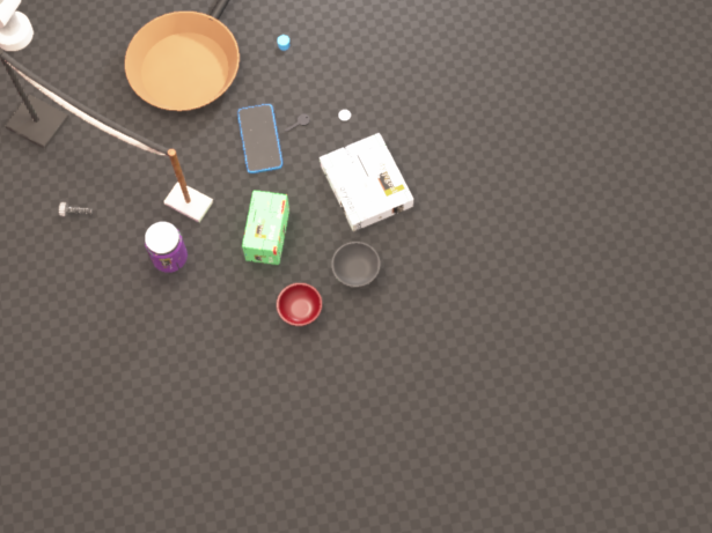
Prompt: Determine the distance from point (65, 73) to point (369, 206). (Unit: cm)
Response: Close to 73cm.

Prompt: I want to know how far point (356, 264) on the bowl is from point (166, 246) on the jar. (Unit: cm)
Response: That's roughly 38cm.

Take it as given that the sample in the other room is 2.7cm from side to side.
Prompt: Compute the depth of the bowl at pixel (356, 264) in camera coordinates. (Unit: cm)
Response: Looks like 250cm.

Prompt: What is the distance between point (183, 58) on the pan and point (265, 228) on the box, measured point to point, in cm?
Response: My estimate is 47cm.

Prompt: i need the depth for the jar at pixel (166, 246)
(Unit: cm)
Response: Around 242cm.

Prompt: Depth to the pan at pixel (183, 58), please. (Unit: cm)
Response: That's 269cm.

